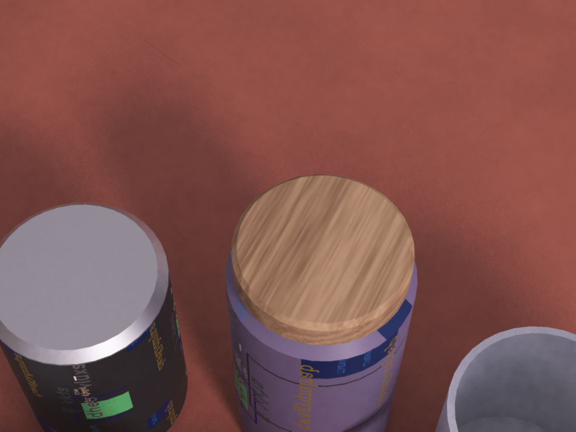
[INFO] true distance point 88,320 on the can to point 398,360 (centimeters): 12
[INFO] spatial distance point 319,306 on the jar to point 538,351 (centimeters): 12
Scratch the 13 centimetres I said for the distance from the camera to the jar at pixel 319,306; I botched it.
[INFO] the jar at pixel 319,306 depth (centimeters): 37
